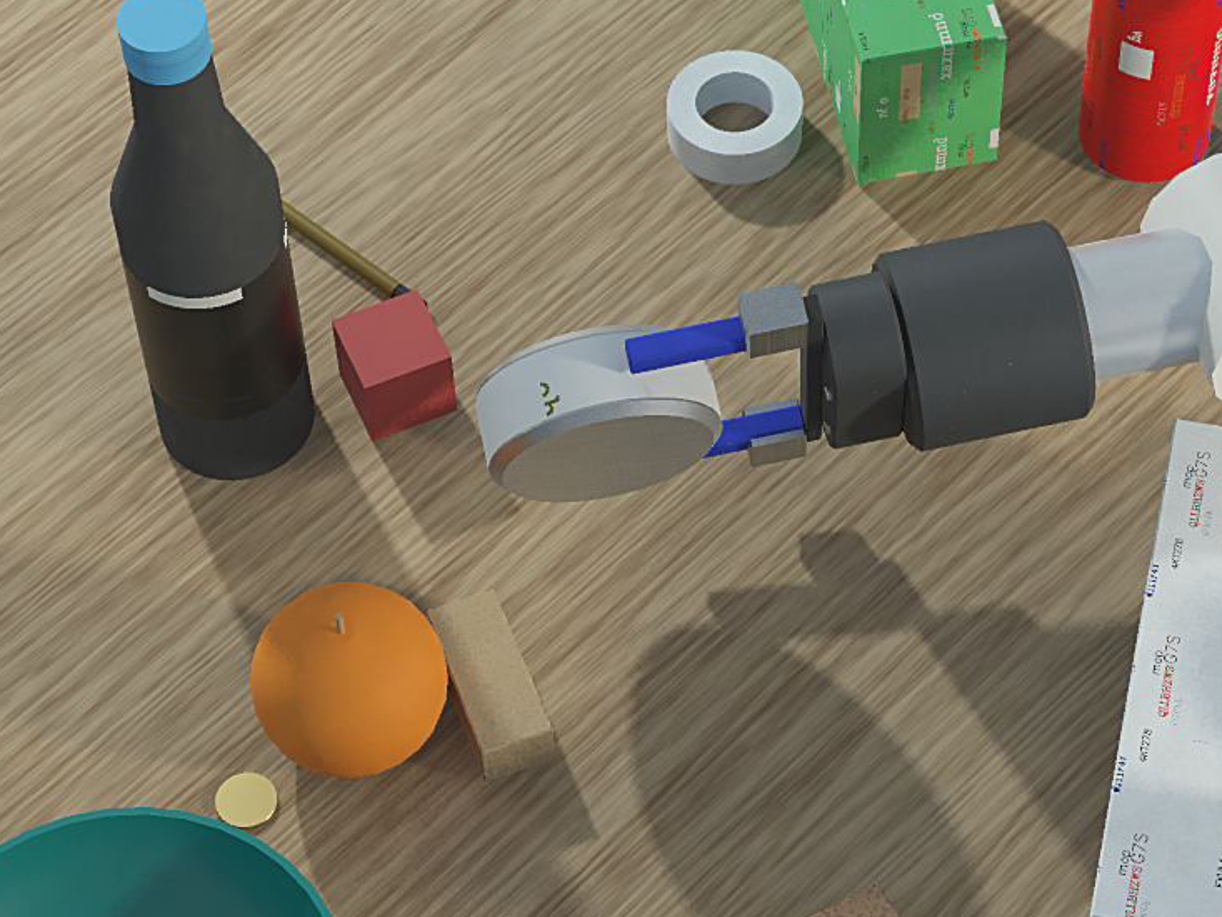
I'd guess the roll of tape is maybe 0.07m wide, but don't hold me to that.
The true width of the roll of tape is 0.05m.
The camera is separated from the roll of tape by 1.47m.
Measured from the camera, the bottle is 1.29m away.
